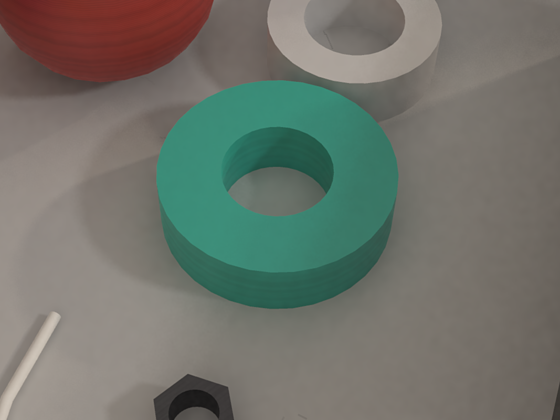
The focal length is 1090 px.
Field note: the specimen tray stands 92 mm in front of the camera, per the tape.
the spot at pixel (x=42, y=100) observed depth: 347 mm
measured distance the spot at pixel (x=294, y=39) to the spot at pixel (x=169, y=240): 77 mm
